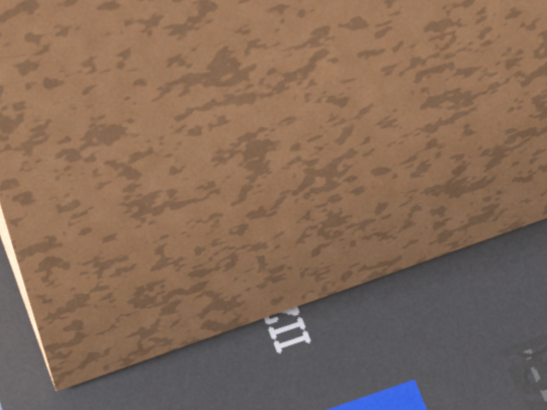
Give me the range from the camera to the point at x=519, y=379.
31.5 centimeters.

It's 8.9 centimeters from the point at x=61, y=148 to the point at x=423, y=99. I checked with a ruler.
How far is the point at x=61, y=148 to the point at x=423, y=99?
8.9 centimeters

